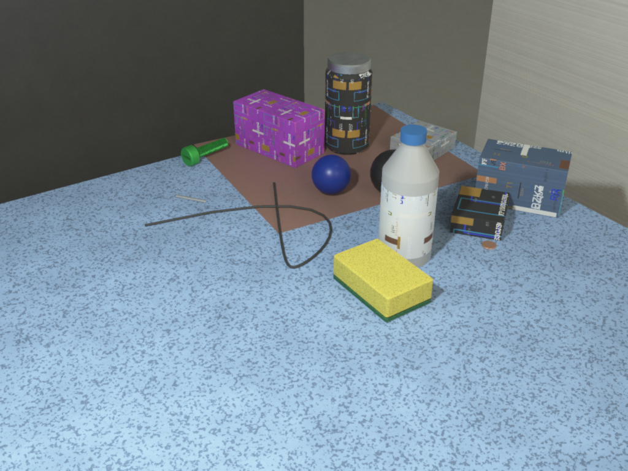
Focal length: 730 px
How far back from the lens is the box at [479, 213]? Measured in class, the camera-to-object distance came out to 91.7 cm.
91.7 cm

